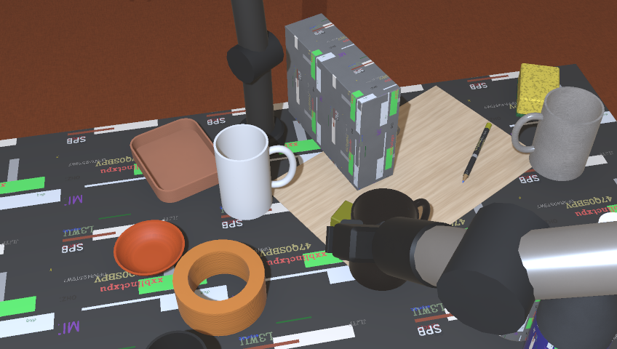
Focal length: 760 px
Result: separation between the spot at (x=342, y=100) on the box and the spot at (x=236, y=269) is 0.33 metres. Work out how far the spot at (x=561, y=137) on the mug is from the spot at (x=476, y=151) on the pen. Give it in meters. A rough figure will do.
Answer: 0.16 metres.
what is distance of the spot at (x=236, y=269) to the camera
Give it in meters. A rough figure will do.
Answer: 1.22 metres.
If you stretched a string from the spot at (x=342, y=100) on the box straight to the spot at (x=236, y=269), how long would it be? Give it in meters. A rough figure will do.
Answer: 0.33 metres.
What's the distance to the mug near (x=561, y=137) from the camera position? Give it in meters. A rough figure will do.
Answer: 1.3 metres.
